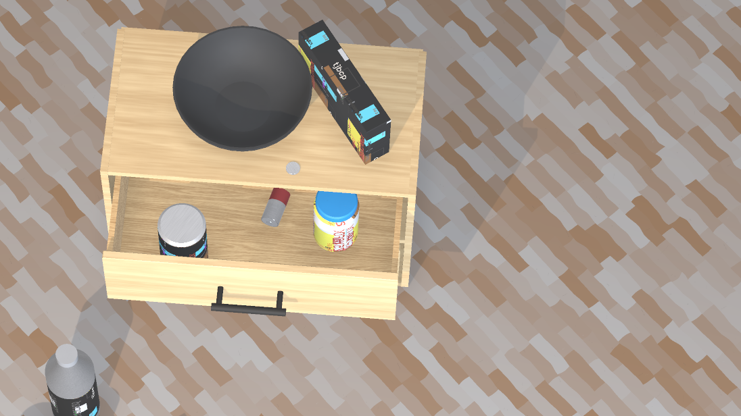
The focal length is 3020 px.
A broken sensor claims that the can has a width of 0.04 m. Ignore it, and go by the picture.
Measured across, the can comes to 0.07 m.
